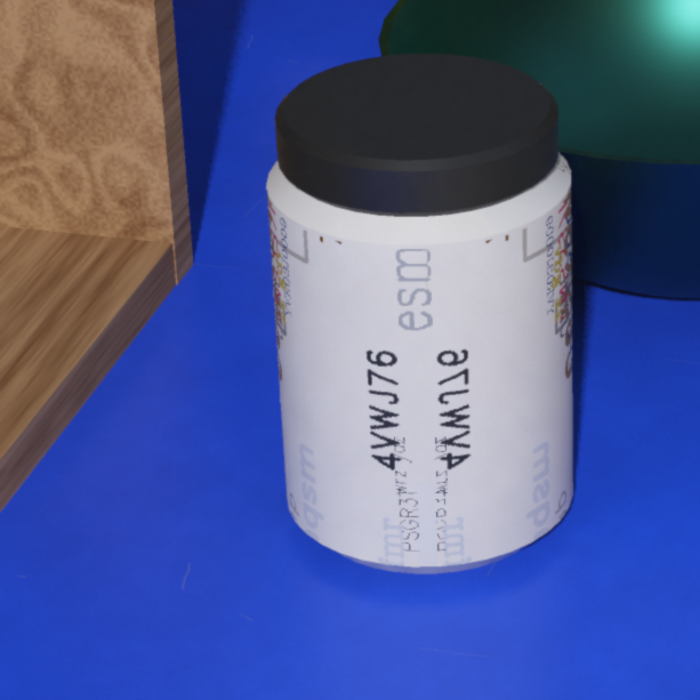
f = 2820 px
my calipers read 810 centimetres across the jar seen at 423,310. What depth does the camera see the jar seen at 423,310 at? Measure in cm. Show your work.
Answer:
810 centimetres can't be right, so I'll go by the picture.
Physical span ≈ 7.5 cm
Edges: (276, 315), (571, 311)
Span in pixels = √((571 − 276)² + (315 − 311)²) = 295 px
Distance = focal length × physical span / span in pixels = 2820 × 7.5 / 295 = 71.7 cm
